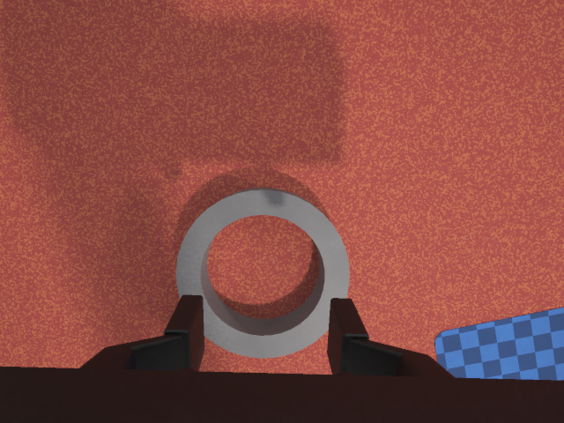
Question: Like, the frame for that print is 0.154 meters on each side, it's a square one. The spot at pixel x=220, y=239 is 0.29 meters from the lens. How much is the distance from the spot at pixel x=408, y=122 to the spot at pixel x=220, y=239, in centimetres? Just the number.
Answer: 17.7

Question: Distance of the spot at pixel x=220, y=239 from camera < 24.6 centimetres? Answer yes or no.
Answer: no

